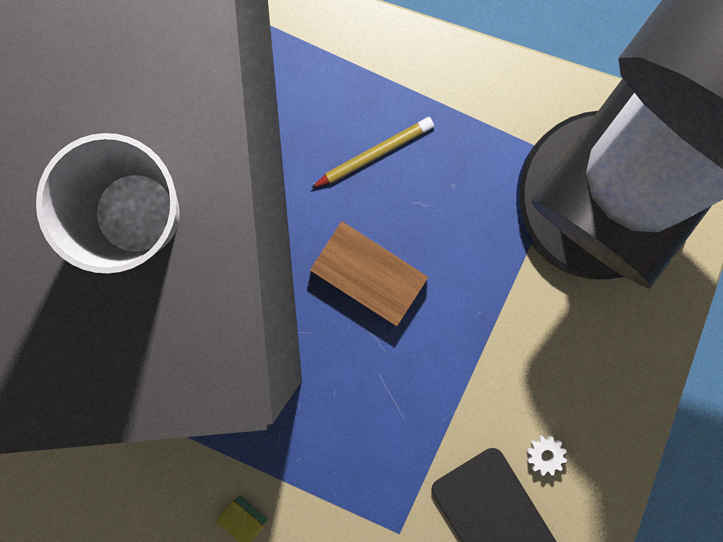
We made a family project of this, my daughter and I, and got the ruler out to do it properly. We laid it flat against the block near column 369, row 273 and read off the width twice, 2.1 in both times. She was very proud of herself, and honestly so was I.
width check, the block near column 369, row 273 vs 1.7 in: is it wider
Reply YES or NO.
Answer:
YES
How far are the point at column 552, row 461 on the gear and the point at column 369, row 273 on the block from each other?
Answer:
about 9.7 in
